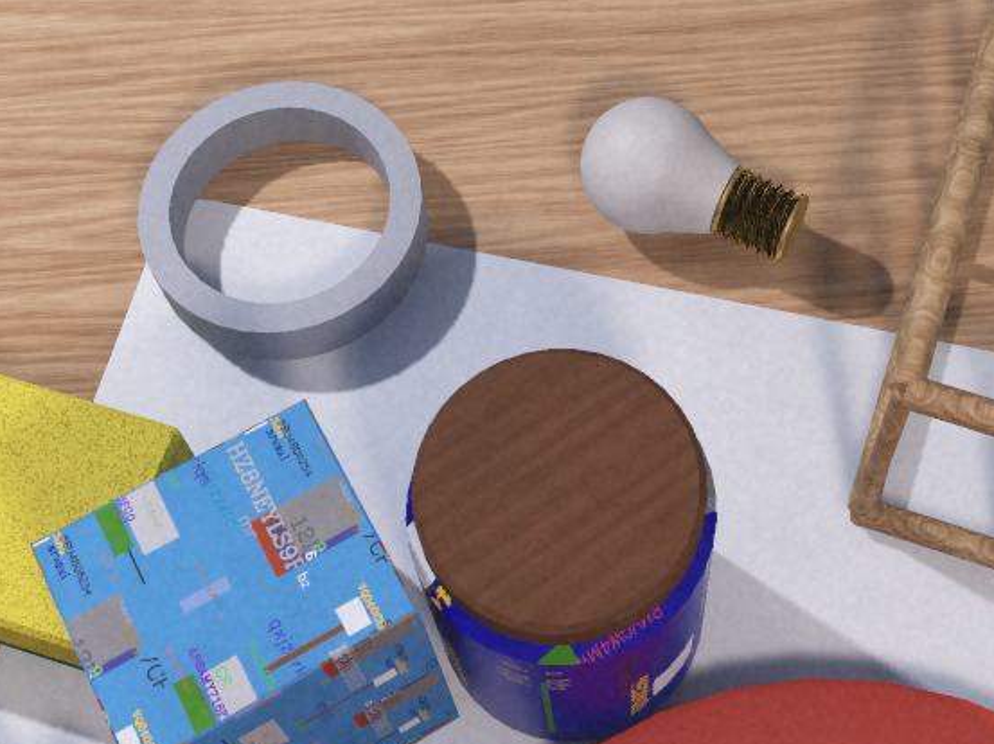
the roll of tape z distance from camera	0.64 m
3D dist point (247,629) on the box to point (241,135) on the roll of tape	0.24 m
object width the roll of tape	0.1 m
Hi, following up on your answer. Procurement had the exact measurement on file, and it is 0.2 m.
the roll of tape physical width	0.2 m
